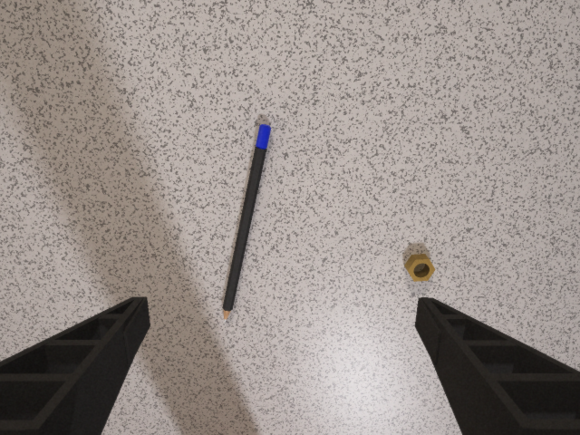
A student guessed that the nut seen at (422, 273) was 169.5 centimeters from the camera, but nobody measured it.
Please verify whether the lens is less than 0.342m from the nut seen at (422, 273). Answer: Yep
